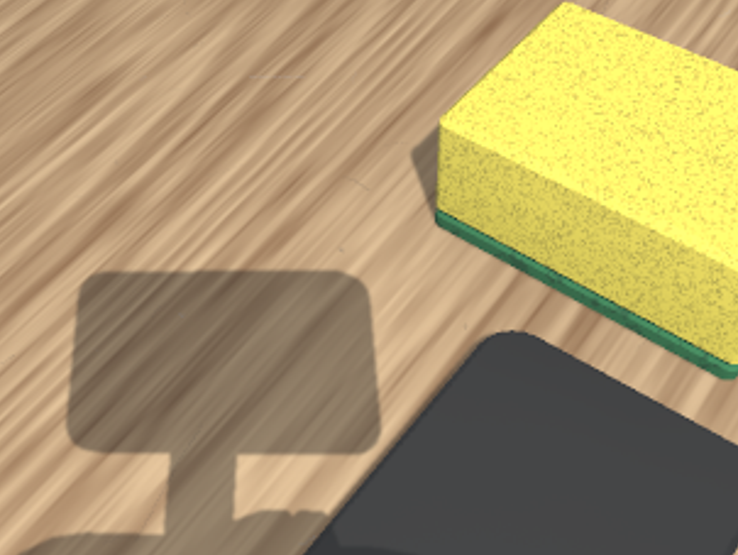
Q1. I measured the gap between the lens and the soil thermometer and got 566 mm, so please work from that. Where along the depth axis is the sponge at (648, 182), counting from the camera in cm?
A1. 23.2cm

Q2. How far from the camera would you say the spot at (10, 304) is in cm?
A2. 26.6cm

